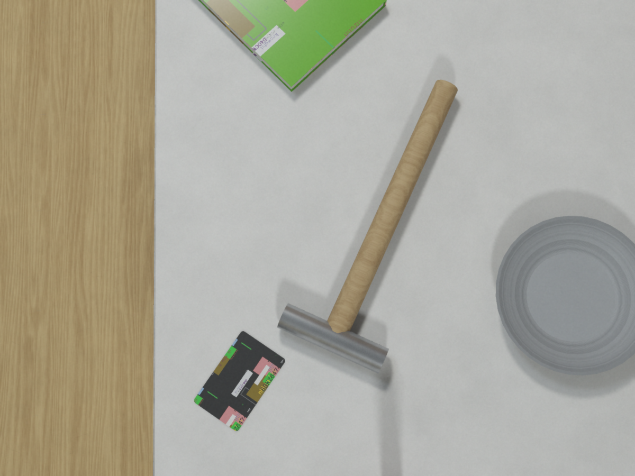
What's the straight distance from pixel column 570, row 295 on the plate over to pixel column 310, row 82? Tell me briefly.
Just about 34.9 cm.

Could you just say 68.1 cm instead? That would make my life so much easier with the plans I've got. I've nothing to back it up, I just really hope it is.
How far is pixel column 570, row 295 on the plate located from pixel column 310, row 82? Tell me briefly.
Straight line: 34.9 cm.

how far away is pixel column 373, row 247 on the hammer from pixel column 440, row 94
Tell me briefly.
17.6 cm

